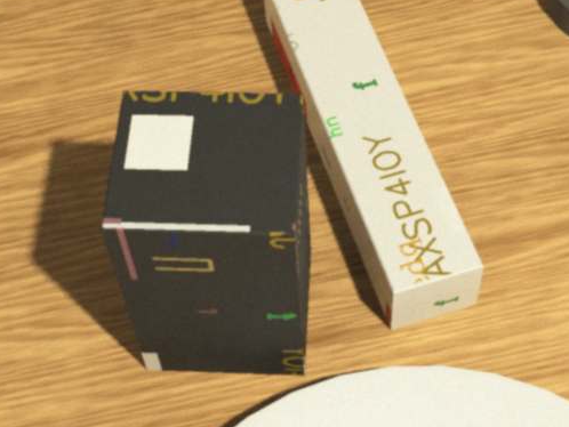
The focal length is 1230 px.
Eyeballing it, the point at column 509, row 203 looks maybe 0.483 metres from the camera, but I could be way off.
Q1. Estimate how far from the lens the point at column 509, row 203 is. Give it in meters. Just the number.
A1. 0.606

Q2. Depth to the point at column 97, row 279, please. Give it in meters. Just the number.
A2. 0.594

